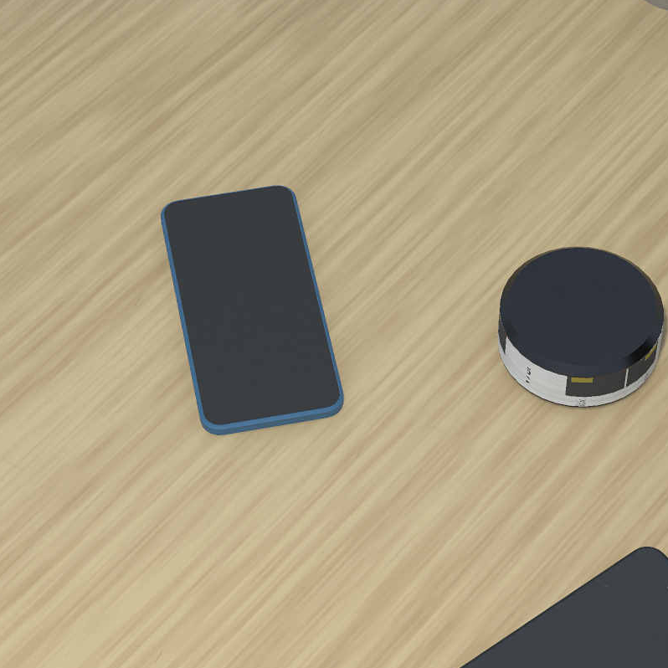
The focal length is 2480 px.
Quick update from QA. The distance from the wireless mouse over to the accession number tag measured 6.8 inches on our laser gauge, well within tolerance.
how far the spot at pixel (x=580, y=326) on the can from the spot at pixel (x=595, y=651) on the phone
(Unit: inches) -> Approx. 7 inches
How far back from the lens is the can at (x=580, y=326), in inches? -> Approx. 50.2 inches
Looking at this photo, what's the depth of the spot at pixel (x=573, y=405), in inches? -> Approx. 50.5 inches
